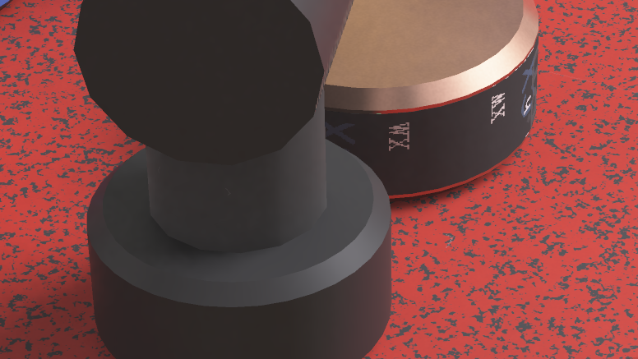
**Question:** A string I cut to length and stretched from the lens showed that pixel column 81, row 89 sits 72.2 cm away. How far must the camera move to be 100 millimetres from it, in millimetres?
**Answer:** 622 millimetres.

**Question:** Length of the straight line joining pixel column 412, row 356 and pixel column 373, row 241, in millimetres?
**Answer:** Approximately 34 millimetres.

